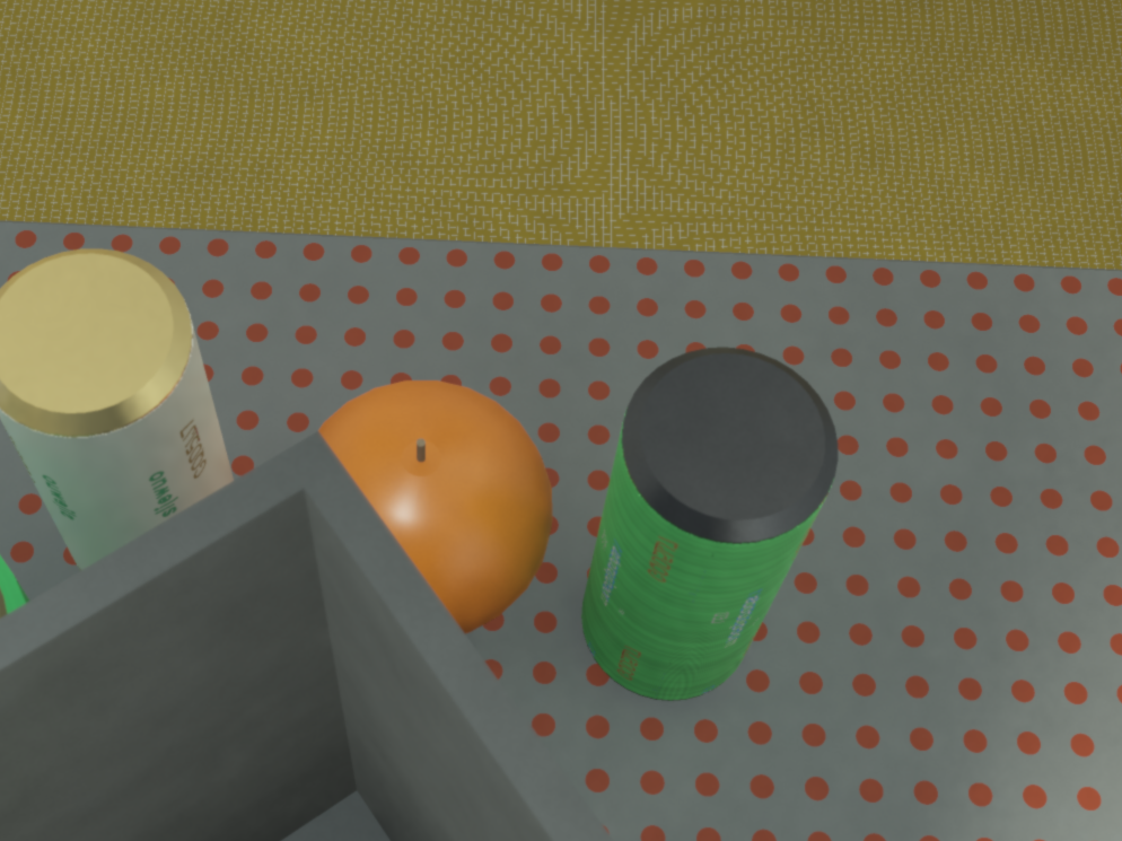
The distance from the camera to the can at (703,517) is 393 millimetres.
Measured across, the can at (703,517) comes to 51 millimetres.
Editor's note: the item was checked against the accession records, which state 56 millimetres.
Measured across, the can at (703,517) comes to 56 millimetres.
